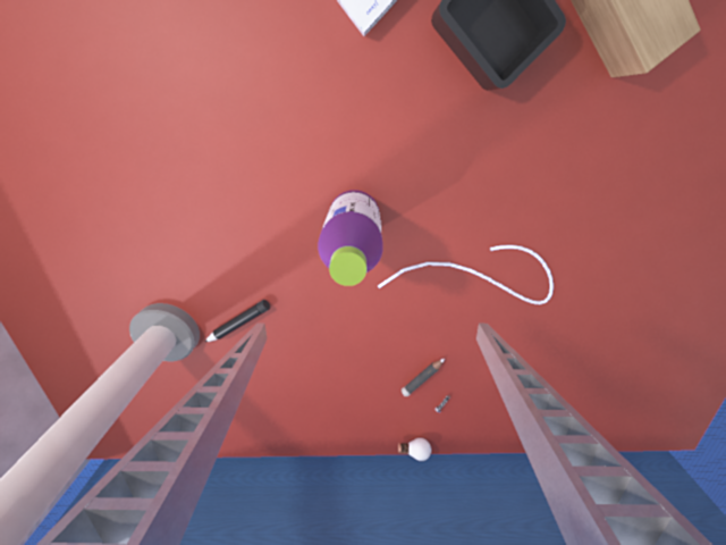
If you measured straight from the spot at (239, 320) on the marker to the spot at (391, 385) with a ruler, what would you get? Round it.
0.25 metres

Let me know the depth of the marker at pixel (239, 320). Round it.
0.46 metres

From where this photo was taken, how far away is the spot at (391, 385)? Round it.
0.53 metres

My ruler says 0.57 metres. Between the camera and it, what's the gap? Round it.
0.57 metres

